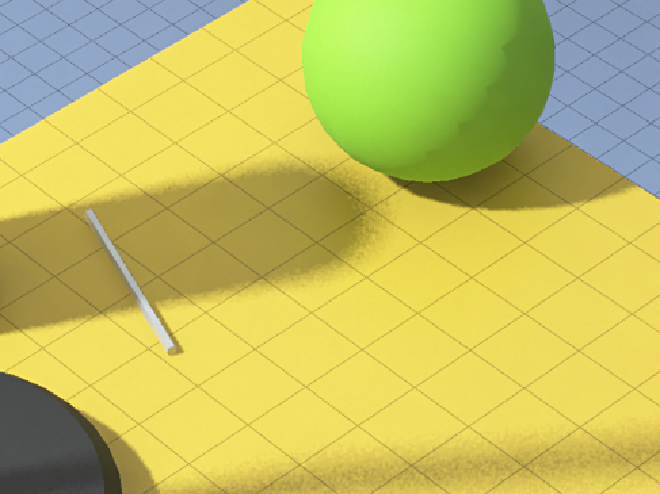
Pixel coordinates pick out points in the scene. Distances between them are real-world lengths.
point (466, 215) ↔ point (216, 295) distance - 9 cm.
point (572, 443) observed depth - 95 cm.
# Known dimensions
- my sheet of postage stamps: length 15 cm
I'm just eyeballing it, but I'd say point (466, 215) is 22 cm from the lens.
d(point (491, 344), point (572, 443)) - 5 cm.
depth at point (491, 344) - 98 cm.
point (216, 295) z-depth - 100 cm.
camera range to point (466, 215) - 103 cm.
